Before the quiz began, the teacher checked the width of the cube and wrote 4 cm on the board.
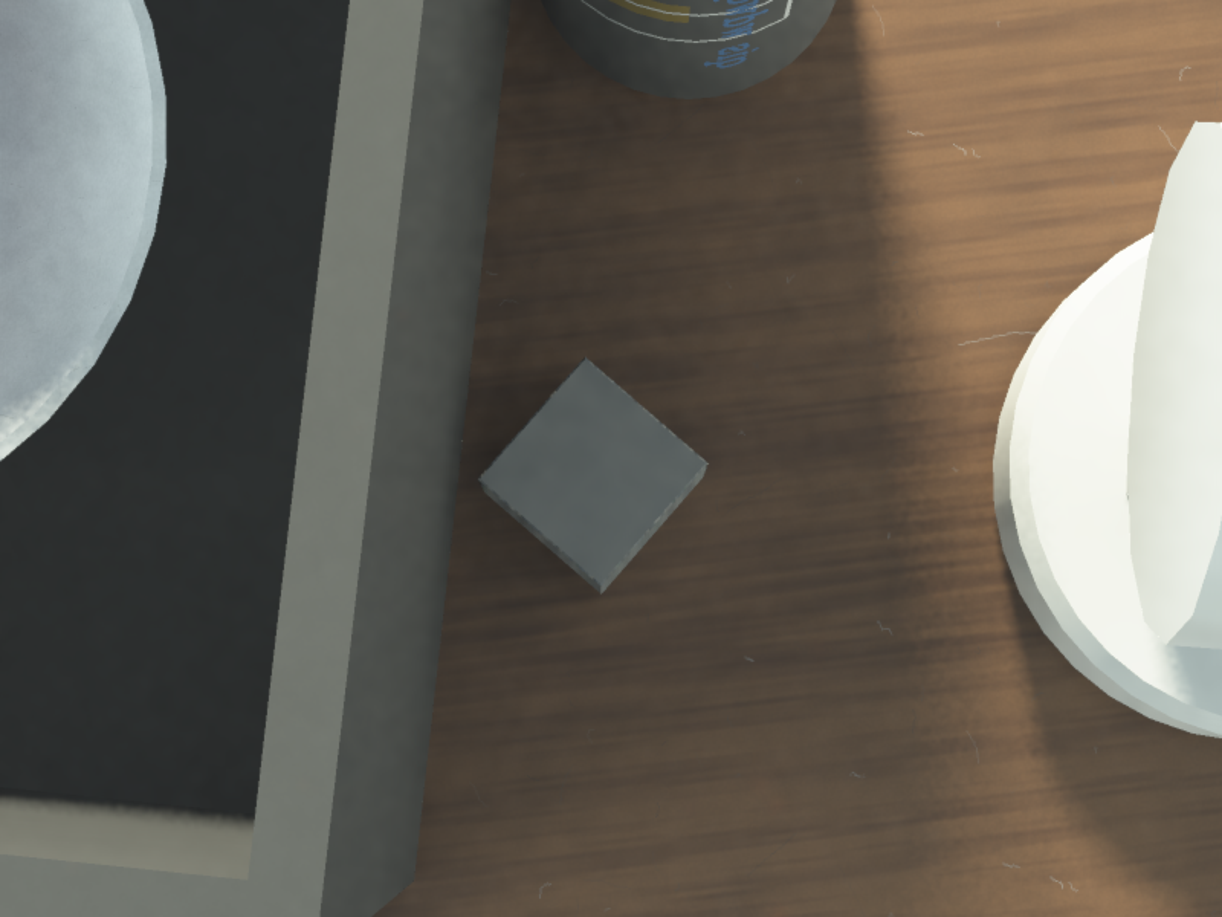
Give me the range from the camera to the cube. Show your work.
Physical size ≈ 4.0 cm (given)
Edges: (530, 420), (656, 529)
Apparent size = sqrt((656 - 530)^2 + (529 - 420)^2) = 167 px
Focal length ≈ 2640 px
Distance = focal length * physical size / apparent size = 2640 * 4.0 / 167 = 63.2 cm
